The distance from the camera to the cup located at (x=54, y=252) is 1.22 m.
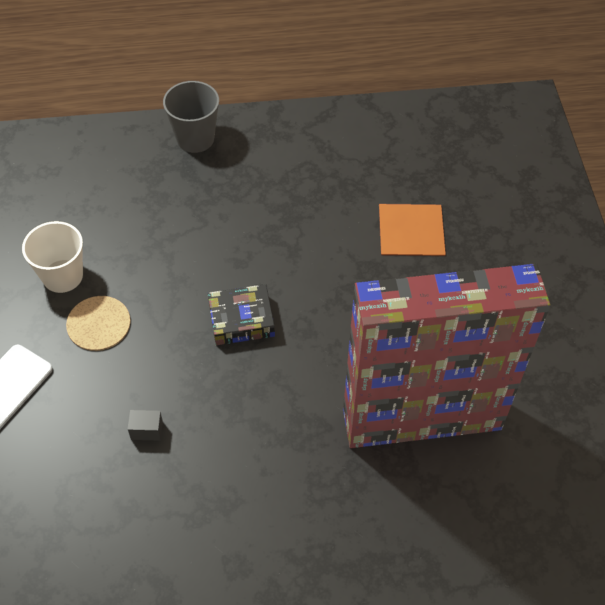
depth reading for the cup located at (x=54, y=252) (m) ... 1.22
